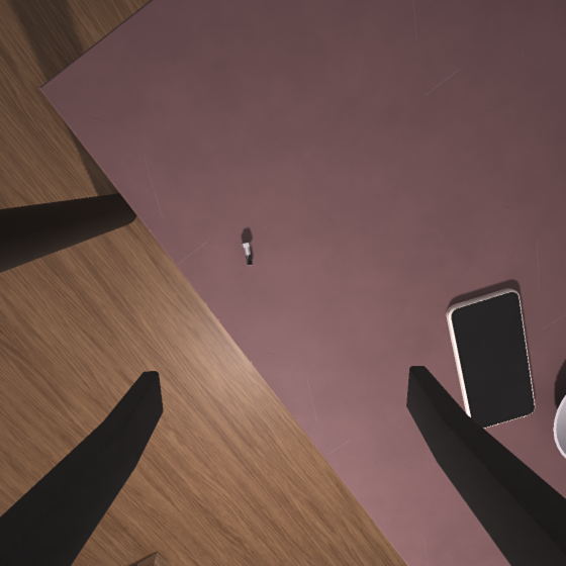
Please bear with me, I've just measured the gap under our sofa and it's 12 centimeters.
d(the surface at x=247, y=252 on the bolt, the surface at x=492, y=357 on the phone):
29 centimeters
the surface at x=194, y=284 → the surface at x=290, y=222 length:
11 centimeters
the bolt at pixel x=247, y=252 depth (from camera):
37 centimeters
